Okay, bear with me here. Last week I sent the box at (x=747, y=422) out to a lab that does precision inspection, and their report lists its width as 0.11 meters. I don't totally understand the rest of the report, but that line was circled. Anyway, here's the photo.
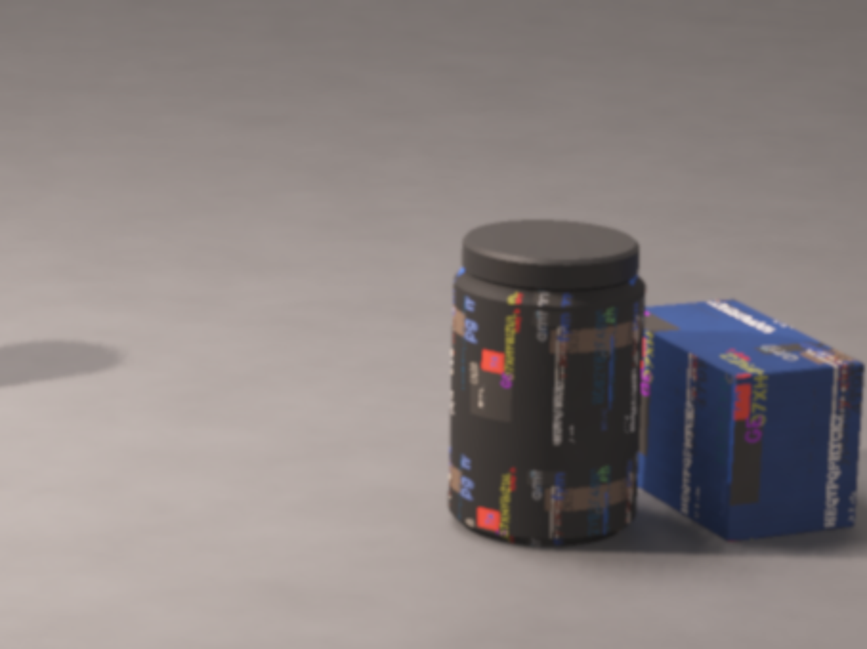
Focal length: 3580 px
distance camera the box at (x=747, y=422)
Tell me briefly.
It's 1.64 meters away.
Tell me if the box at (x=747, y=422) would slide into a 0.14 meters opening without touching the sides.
yes
